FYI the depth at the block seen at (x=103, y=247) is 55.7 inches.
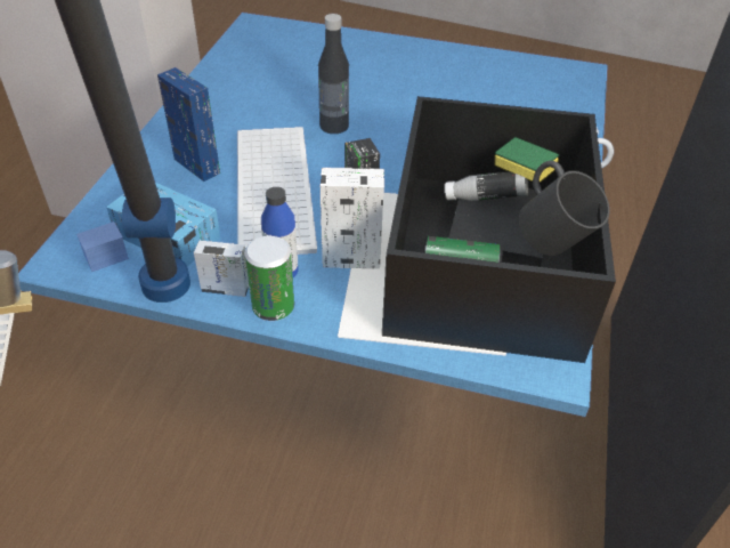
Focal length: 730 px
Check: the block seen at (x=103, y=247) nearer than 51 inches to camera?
no
